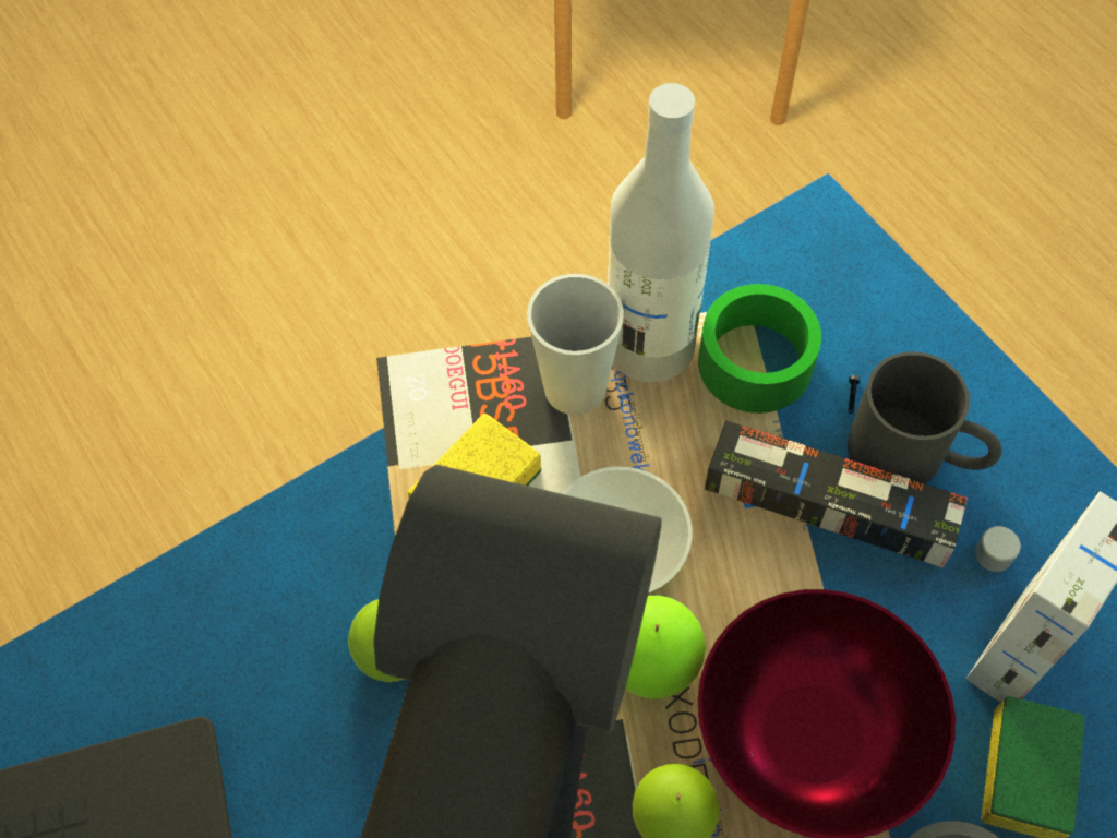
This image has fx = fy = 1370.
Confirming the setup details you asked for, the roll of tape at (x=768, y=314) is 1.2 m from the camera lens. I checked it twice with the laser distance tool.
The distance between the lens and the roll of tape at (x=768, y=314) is 1.2 m.
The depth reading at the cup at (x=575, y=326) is 1.157 m.
